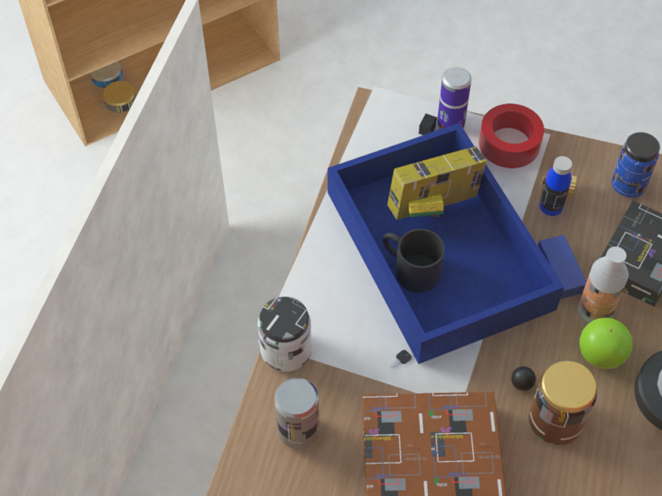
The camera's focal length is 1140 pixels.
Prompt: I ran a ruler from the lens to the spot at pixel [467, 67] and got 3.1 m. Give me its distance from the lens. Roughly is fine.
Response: 3.1 m.

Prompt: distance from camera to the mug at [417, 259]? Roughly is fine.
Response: 2 m.

